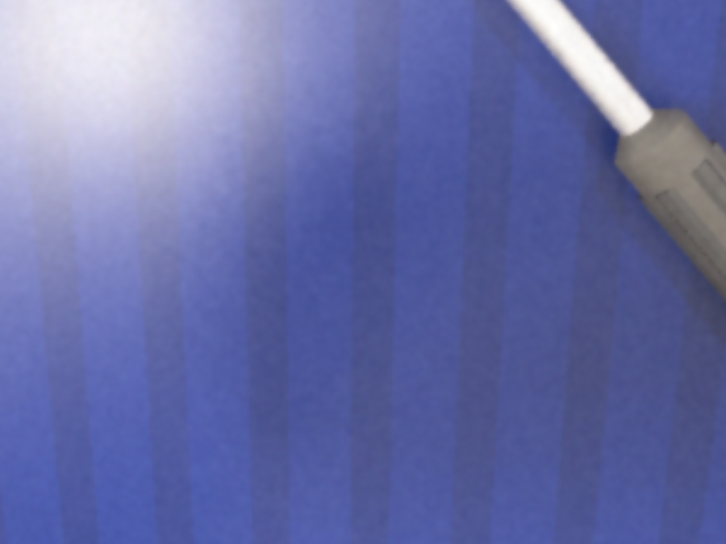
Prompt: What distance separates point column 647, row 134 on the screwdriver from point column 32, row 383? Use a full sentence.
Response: Measured in 3D, the distance from point column 647, row 134 on the screwdriver to point column 32, row 383 is 12 cm.

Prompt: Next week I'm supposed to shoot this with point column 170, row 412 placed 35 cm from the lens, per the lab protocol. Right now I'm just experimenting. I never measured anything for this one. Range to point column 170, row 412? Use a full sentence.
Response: In camera coordinates, point column 170, row 412 has a depth of 21 cm.

